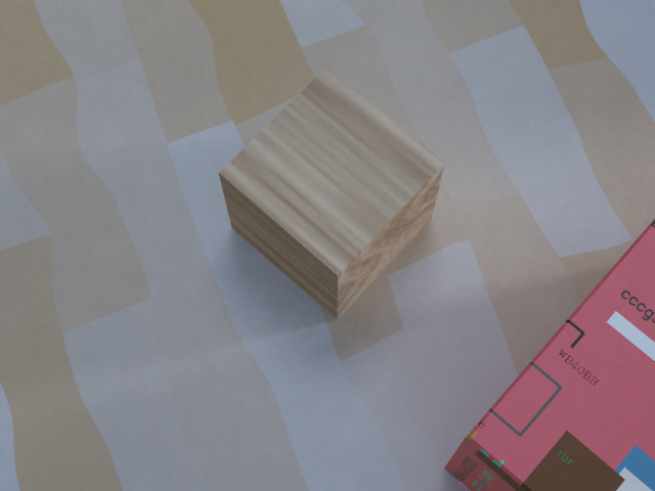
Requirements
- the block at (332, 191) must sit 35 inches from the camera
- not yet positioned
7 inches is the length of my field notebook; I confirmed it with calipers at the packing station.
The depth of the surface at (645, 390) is 11 inches.
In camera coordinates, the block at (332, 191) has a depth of 12 inches.
